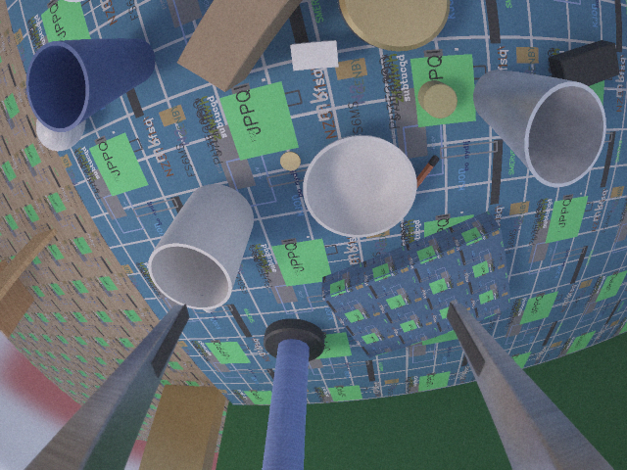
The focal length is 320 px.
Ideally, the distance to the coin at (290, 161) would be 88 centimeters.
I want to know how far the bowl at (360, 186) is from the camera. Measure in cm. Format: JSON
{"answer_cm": 31.2}
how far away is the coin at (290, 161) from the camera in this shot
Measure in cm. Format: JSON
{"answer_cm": 30.1}
